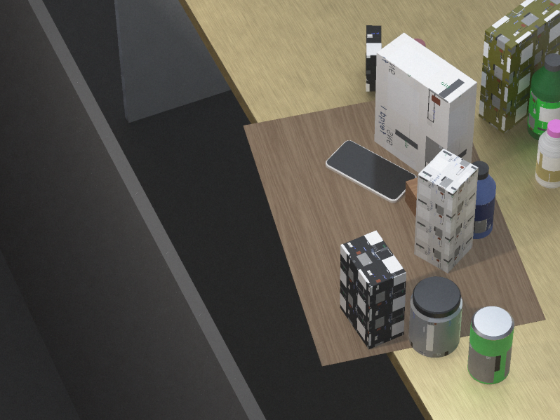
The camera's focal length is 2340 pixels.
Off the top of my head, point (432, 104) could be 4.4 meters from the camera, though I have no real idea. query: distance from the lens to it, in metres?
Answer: About 3.79 meters.
